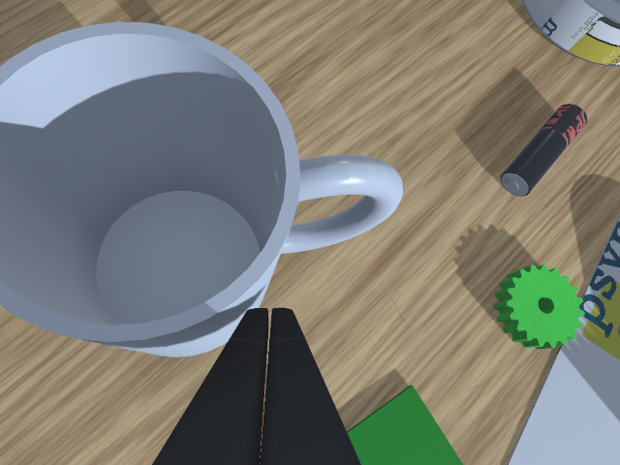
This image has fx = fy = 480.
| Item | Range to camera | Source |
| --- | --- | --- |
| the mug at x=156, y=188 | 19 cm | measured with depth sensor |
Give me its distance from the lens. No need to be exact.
Using the given value, 19 cm.
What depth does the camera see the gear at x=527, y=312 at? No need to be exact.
Depth: 20 cm.
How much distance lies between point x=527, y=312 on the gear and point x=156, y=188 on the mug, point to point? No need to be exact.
16 cm
